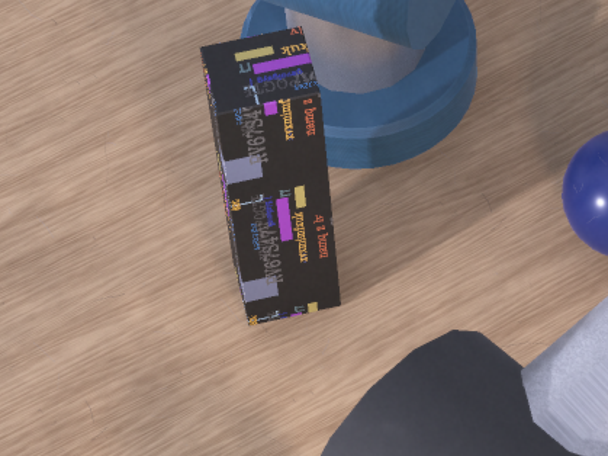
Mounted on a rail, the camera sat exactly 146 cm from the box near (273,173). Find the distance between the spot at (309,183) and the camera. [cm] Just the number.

148

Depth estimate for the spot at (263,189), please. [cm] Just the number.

147

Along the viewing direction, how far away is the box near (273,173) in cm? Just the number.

146

